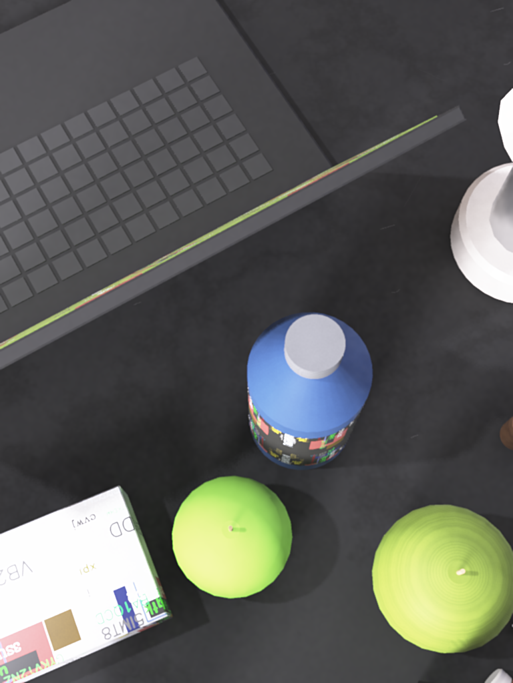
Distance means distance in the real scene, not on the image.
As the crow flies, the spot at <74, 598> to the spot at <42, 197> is 280 mm.
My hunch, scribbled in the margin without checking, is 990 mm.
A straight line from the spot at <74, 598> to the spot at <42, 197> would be 280 mm long.
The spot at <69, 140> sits 650 mm from the camera.
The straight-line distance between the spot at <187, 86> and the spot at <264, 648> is 399 mm.
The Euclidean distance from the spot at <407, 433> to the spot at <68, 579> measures 234 mm.
